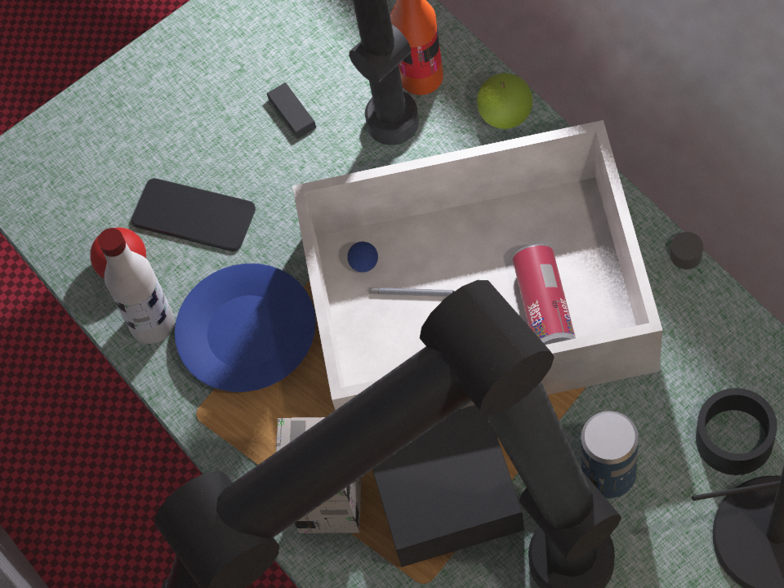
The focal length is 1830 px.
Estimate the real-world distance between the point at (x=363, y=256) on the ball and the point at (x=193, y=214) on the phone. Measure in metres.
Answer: 0.25 meters
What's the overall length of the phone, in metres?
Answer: 0.16 meters
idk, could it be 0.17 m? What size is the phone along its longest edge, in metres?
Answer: 0.16 meters
